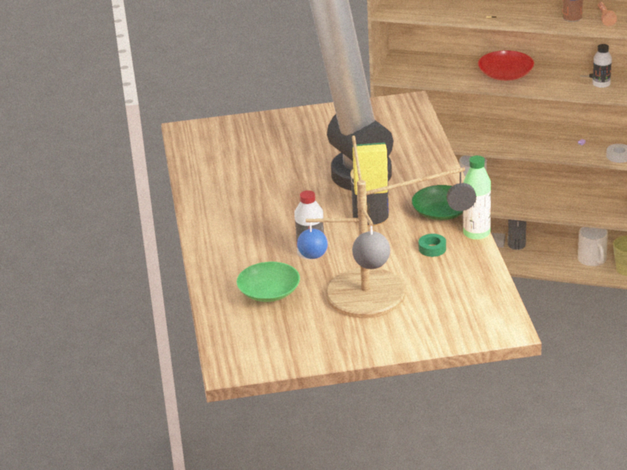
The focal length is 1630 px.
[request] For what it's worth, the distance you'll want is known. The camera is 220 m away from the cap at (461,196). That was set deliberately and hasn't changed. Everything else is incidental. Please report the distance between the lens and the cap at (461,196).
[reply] It looks closer to 2.99 m, so I'd double-check that 220 m.
